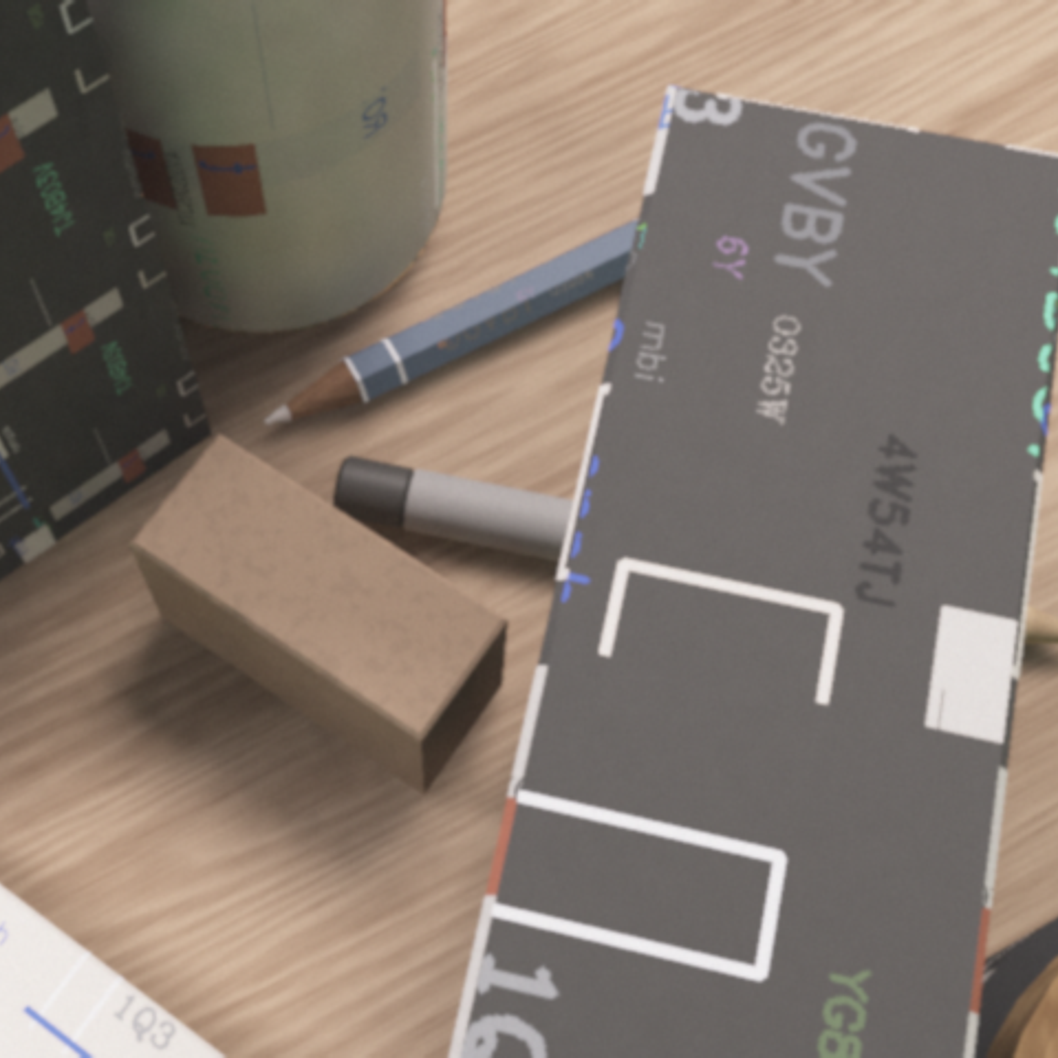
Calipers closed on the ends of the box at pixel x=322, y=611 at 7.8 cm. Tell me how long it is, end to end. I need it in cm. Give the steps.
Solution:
Real size = 7.8 cm, as given
Answer: 7.8 cm
